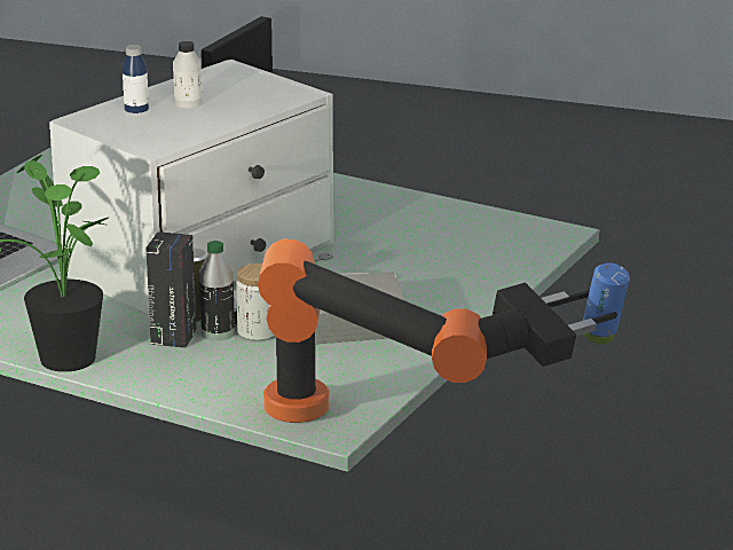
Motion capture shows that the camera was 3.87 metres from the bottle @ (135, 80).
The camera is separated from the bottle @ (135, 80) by 3.87 metres.
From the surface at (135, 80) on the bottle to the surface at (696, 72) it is 3.09 metres.
